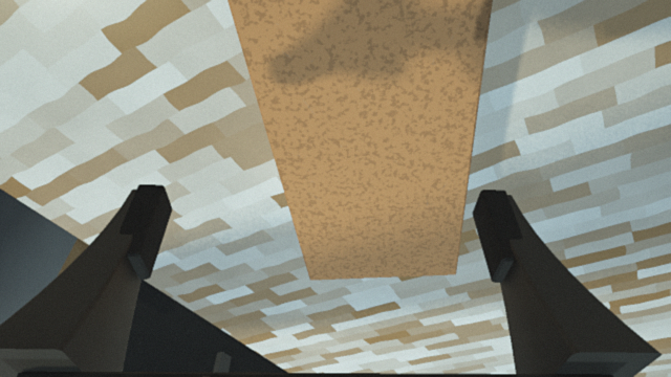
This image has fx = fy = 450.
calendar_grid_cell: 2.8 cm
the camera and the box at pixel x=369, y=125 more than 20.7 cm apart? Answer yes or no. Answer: No
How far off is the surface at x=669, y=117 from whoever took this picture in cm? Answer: 16.9 cm
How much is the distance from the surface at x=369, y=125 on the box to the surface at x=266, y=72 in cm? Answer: 3.6 cm
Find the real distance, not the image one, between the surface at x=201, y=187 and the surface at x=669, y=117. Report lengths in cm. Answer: 19.3 cm
